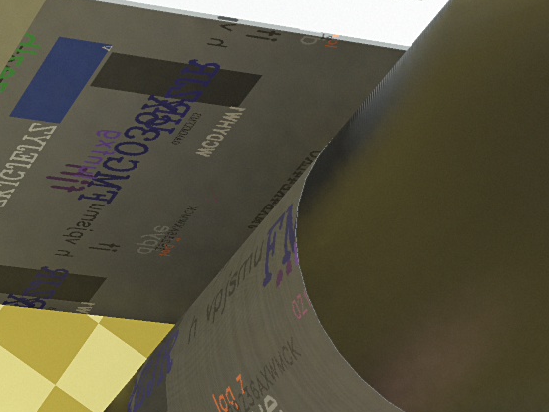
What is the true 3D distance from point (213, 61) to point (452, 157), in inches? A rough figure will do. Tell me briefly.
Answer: roughly 4 inches
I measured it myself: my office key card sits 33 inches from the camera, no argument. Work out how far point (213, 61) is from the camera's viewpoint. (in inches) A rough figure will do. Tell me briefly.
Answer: Roughly 26 inches from the viewpoint.
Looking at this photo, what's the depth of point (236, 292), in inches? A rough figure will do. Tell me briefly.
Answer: I'd say 26 inches.
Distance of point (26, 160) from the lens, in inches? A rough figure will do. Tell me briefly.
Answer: Point (26, 160) sits about 27 inches away.
